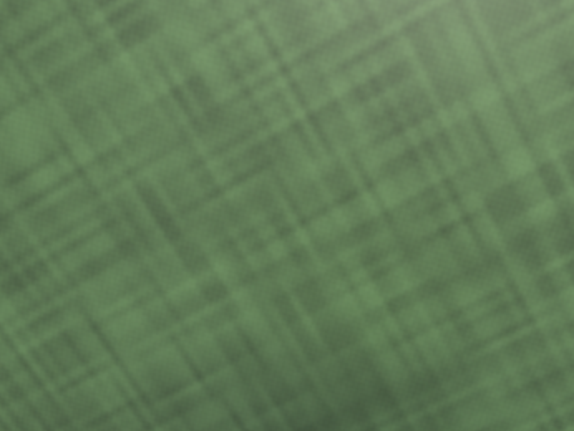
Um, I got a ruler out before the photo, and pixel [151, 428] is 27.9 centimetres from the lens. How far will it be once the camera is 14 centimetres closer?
13.9 centimetres.

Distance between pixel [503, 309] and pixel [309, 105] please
10.2 centimetres.

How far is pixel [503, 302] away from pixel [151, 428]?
14.6 centimetres.

